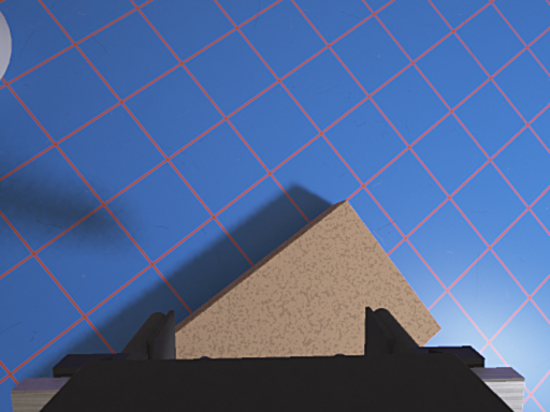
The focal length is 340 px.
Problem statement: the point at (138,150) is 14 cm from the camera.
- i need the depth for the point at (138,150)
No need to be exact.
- 14 cm
